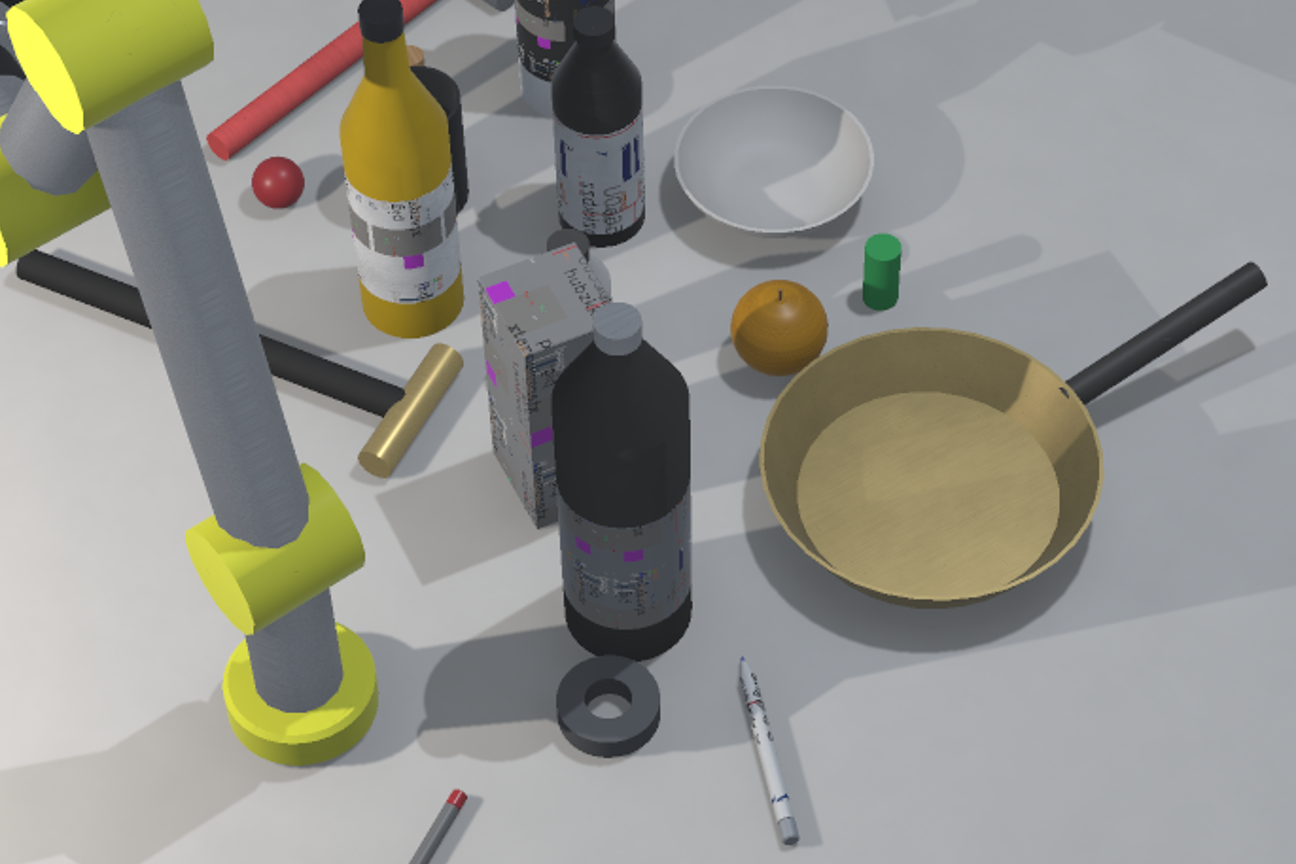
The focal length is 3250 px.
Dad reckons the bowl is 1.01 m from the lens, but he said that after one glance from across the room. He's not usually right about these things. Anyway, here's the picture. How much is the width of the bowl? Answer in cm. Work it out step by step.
Depth ≈ 246.3 cm
Endpoints: (674, 161), (873, 161)
Apparent span = 873 − 674 = 199 px
True span = depth × apparent span ÷ focal length = 246.3 × 199 ÷ 3250 = 15.1 cm
